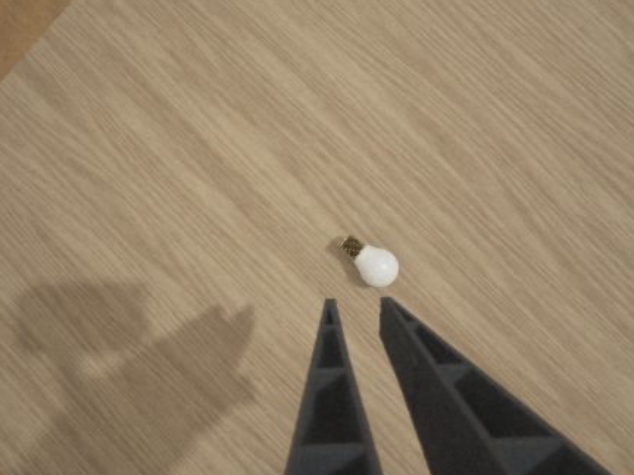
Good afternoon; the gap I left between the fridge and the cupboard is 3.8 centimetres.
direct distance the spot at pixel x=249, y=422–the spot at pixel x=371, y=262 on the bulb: 15 centimetres
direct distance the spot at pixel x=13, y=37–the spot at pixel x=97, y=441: 132 centimetres
